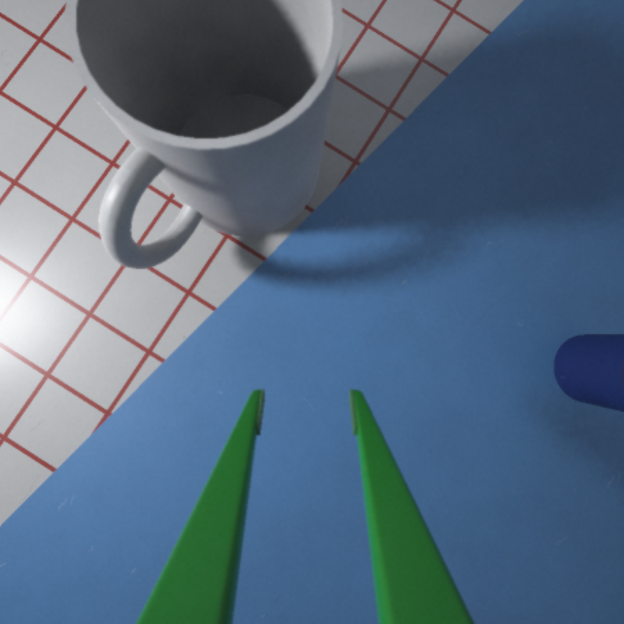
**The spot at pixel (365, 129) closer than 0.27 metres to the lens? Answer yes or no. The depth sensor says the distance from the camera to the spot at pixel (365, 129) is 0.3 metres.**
no

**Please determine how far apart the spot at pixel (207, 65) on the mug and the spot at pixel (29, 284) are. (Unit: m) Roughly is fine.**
0.18

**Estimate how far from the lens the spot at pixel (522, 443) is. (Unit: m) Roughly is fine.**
0.29

